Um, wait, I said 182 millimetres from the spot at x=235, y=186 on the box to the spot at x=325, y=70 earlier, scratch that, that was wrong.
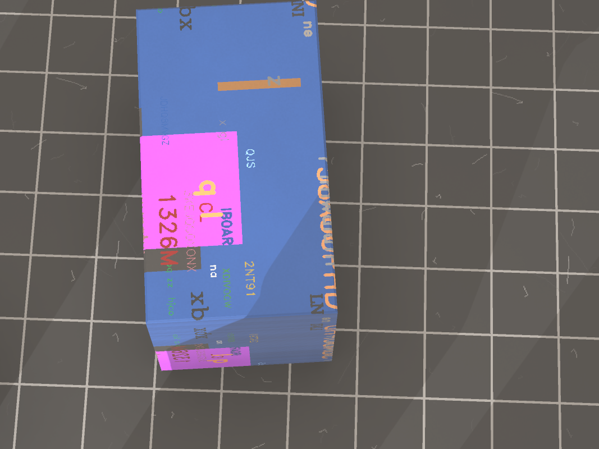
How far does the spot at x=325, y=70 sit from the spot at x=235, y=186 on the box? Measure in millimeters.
~108 millimetres
